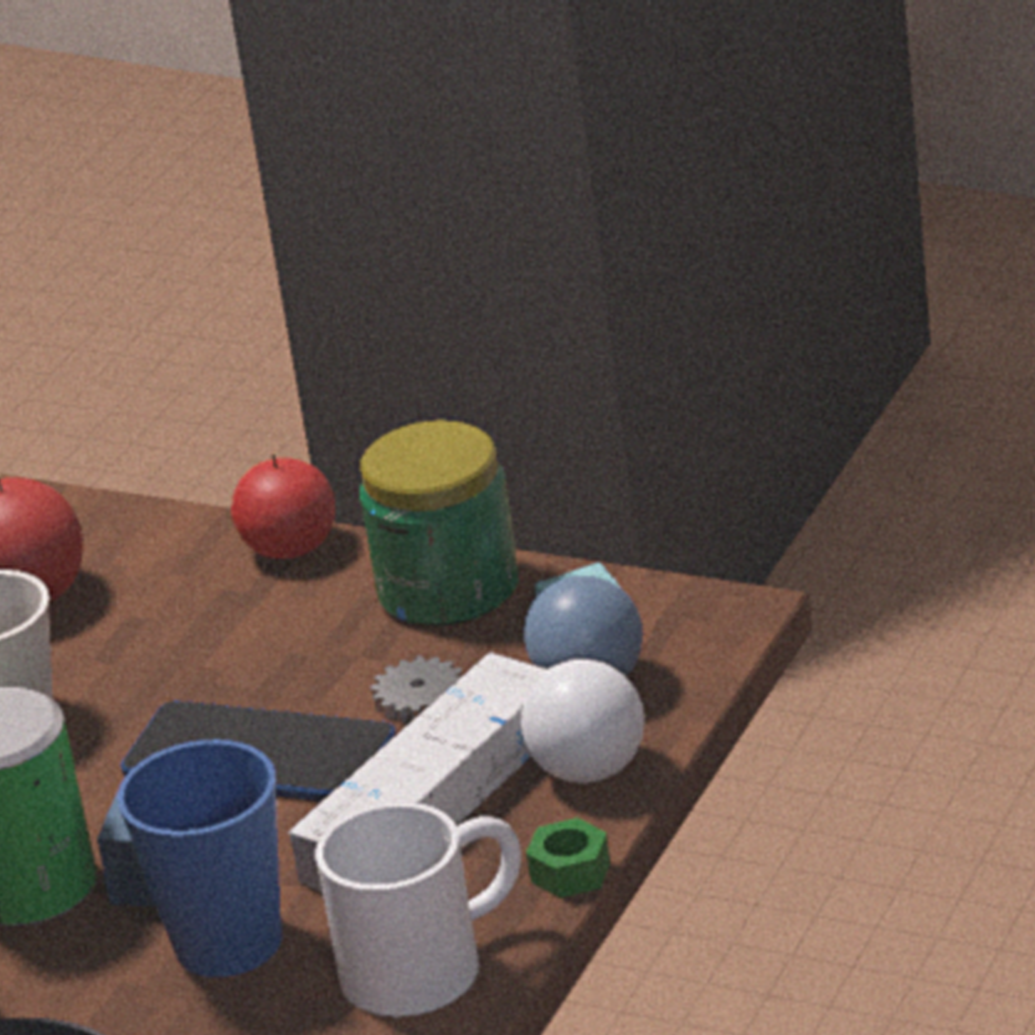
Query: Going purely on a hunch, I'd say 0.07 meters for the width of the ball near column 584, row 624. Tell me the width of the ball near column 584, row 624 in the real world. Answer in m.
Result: 0.06 meters
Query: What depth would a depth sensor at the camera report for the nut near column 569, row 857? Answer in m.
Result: 2.1 meters
